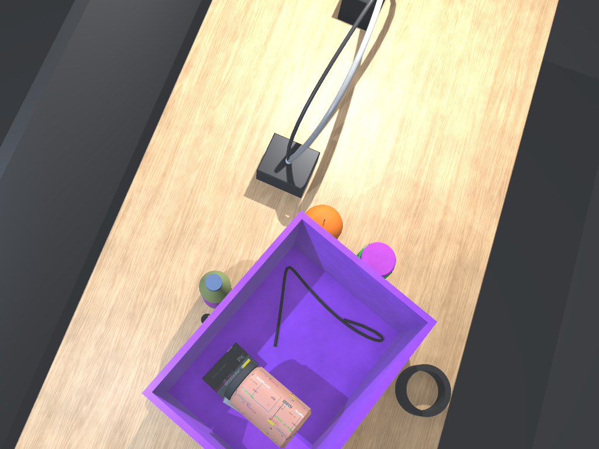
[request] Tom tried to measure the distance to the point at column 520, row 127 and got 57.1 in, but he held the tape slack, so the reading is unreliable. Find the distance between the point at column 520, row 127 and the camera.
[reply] Around 56.5 in
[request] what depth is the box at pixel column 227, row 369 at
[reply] Around 48.3 in
